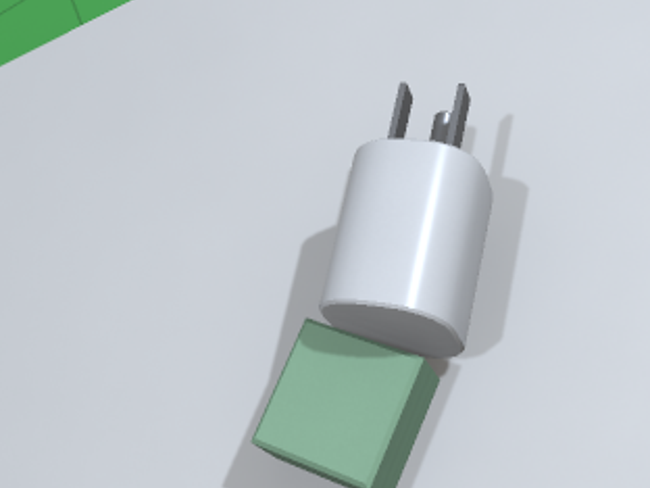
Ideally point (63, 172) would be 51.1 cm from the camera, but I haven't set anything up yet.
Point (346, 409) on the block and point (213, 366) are 4.5 cm apart.
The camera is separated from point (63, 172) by 27.3 cm.
